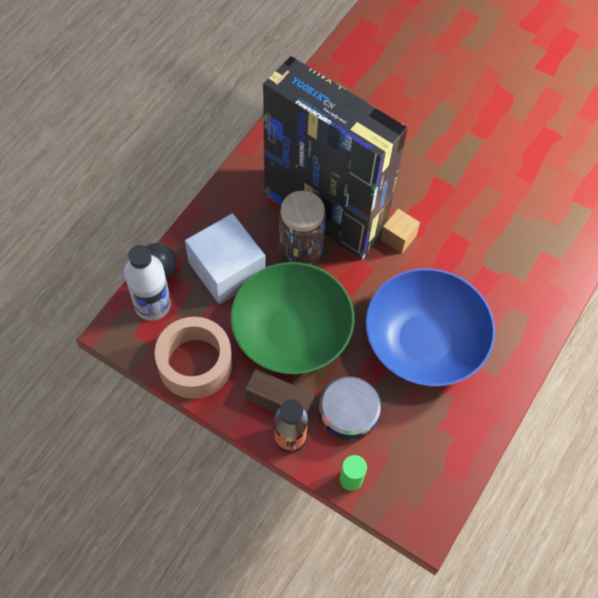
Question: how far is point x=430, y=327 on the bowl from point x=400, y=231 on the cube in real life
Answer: roughly 153 mm

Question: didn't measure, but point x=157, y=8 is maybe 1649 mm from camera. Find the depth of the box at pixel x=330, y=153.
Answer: roughly 1232 mm

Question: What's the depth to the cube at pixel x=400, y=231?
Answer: roughly 1384 mm

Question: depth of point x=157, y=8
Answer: roughly 2793 mm

